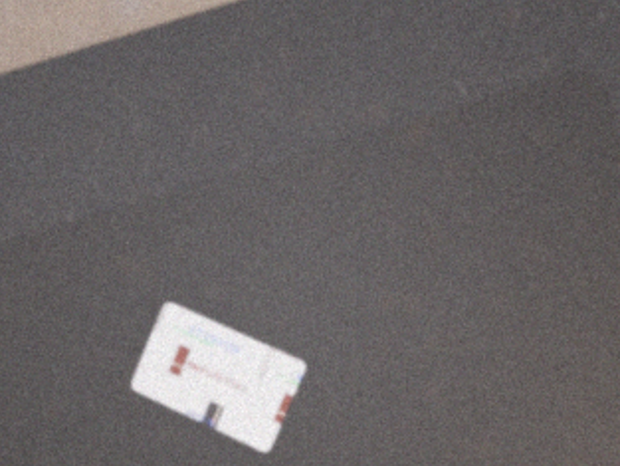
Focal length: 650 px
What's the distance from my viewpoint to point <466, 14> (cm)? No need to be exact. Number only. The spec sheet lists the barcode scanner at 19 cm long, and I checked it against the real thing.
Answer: 36
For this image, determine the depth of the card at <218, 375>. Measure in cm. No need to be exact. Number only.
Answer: 35
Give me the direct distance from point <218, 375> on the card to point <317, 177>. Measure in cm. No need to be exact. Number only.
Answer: 12
